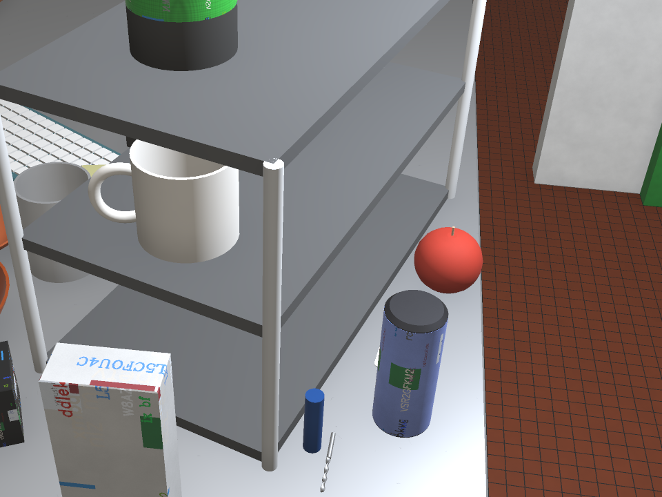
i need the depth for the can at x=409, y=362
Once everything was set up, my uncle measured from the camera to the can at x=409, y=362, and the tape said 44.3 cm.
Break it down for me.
Distance ≈ 44.3 cm (as stated)
No estimate is needed, so the answer is 44.3 cm.
